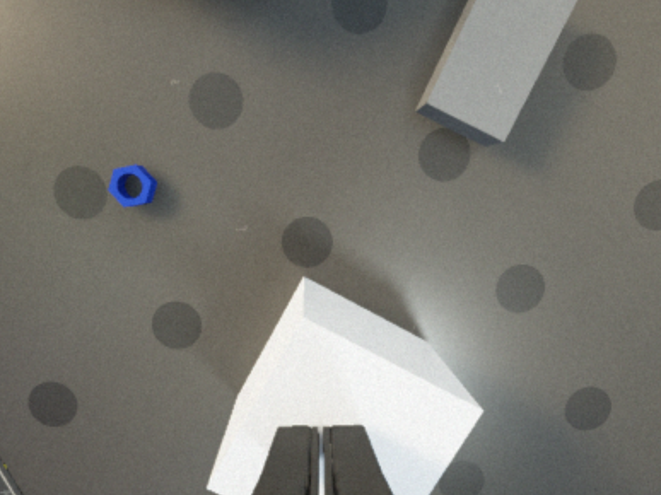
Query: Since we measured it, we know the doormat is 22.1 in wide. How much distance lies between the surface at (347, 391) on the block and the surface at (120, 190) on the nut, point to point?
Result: ~4 in
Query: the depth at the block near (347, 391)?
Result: It's roughly 4.5 in from the lens.
